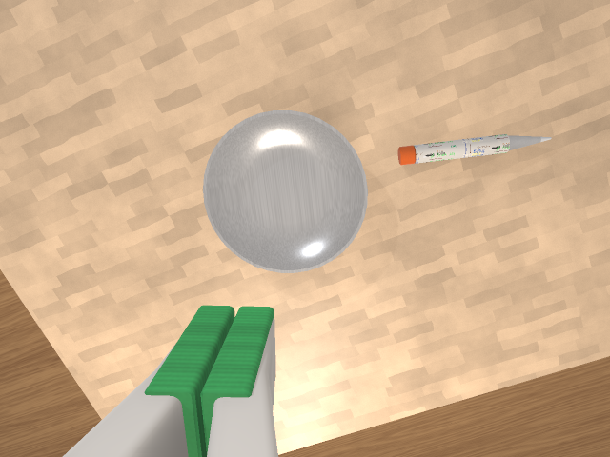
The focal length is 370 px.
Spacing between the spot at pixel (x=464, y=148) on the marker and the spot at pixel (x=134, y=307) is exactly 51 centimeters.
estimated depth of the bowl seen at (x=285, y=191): 49 centimeters
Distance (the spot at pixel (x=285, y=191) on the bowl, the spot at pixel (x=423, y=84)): 22 centimeters
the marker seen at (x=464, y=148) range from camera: 44 centimeters
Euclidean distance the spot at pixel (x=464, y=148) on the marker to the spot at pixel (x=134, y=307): 51 centimeters
